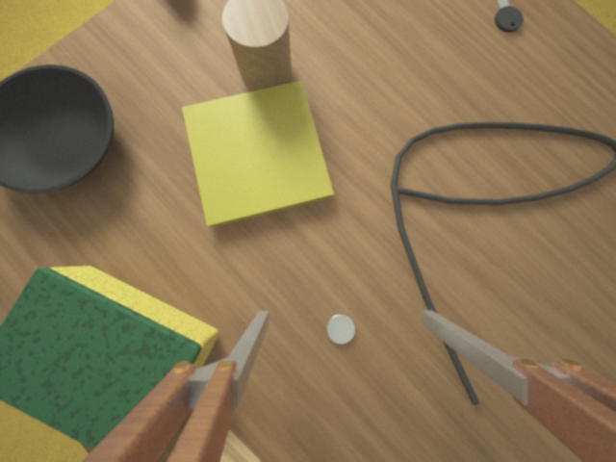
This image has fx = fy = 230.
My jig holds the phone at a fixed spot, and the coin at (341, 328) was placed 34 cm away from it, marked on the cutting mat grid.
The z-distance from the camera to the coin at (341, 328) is 34 cm.
